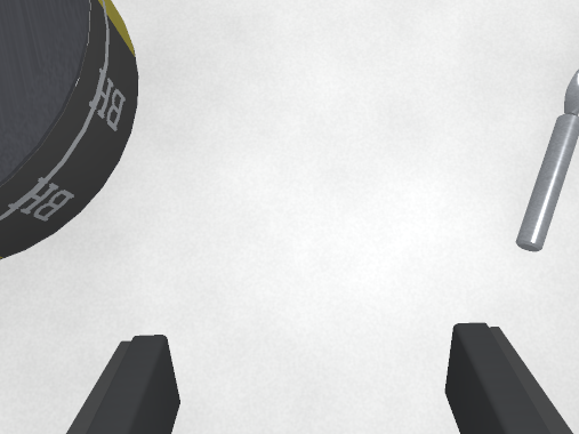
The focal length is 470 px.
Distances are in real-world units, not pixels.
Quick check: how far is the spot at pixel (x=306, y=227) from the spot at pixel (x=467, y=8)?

approx. 72 millimeters

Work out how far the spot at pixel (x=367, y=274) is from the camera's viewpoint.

approx. 110 millimeters

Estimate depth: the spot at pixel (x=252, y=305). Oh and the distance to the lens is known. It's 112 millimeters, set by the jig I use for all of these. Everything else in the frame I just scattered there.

112 millimeters

